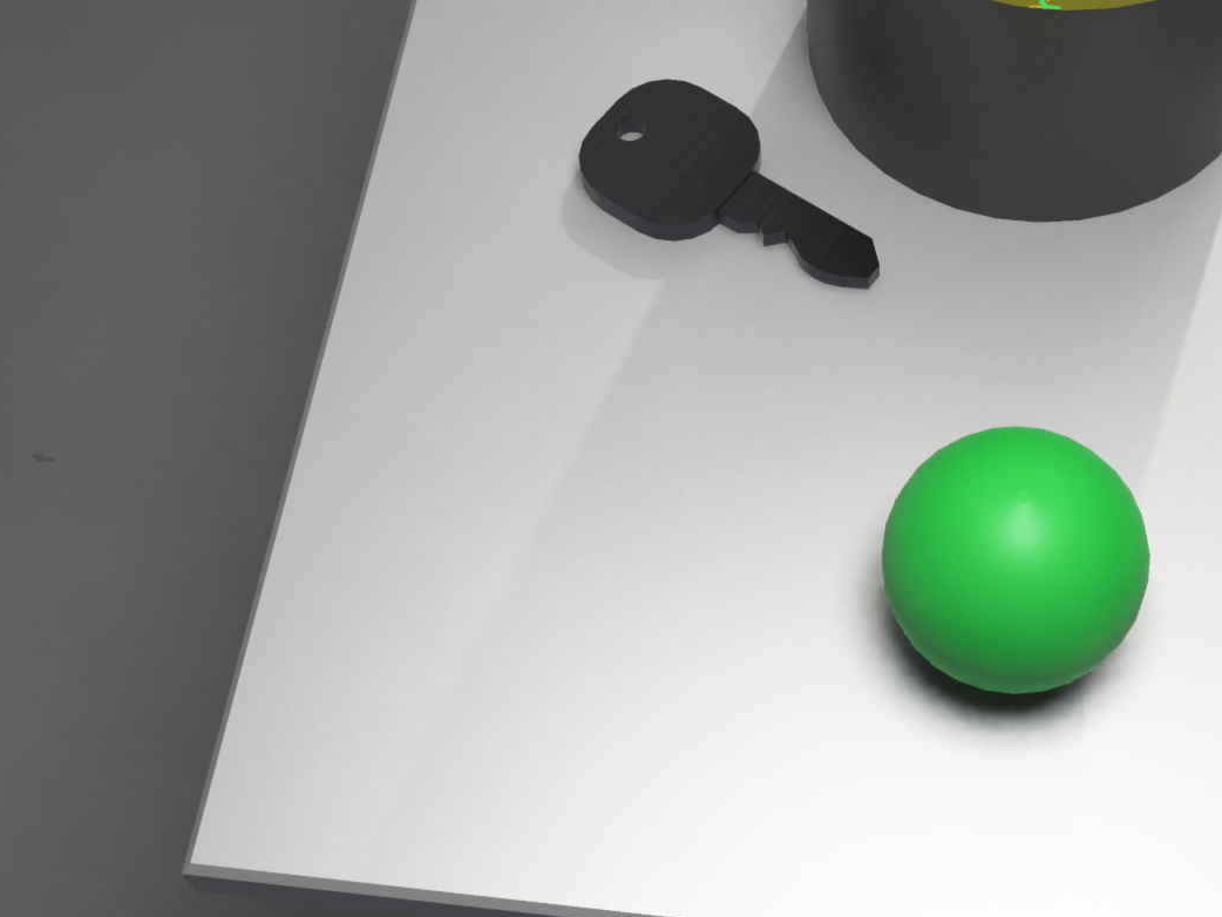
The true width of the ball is 28 mm.
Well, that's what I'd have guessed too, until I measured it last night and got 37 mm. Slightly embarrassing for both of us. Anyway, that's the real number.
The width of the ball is 37 mm.
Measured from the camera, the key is 363 mm away.
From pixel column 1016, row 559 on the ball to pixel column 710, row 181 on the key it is 102 mm.
